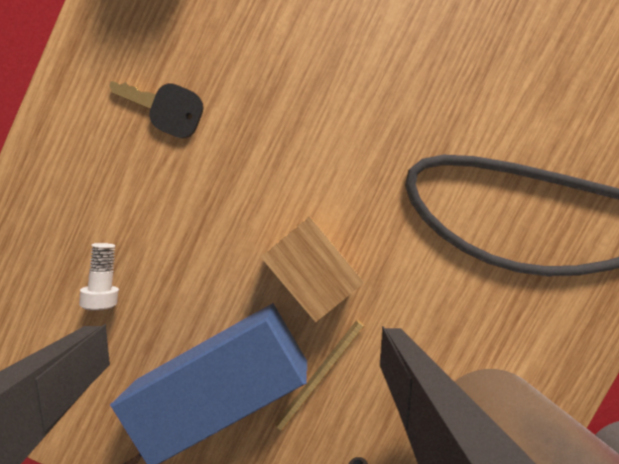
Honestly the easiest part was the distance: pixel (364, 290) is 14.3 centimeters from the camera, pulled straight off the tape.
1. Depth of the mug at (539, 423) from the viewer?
Roughly 10.8 centimeters
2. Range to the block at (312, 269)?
Roughly 12.6 centimeters
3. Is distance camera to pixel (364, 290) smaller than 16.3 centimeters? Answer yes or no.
Yes
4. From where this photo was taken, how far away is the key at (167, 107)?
Roughly 13.6 centimeters
